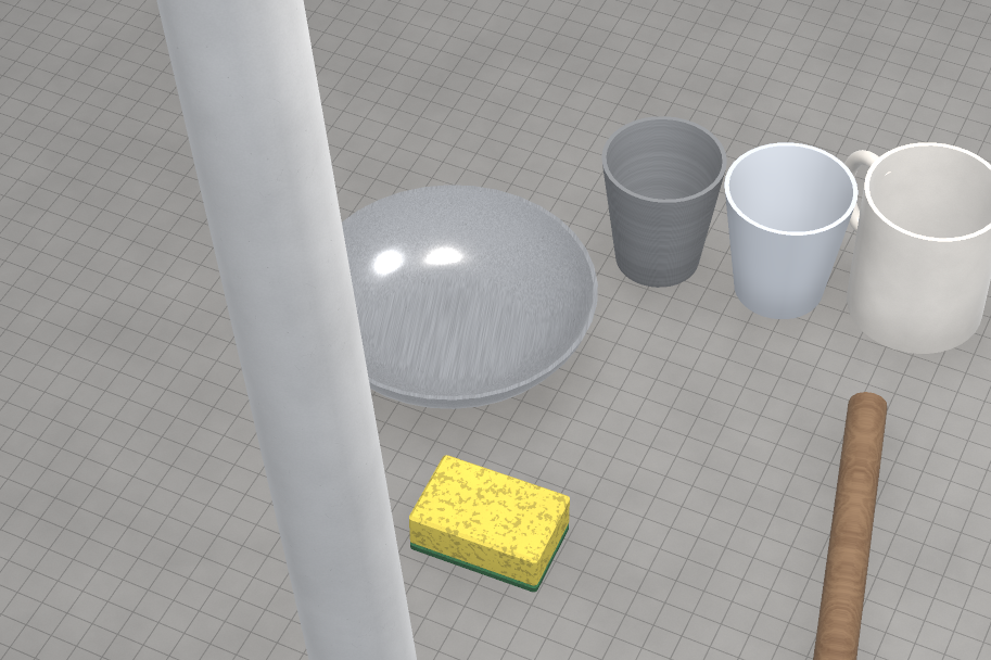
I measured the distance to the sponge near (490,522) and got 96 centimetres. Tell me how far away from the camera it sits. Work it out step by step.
Depth = 96.0 cm (as stated)
There's nothing to calculate: the depth is 96.0 cm.
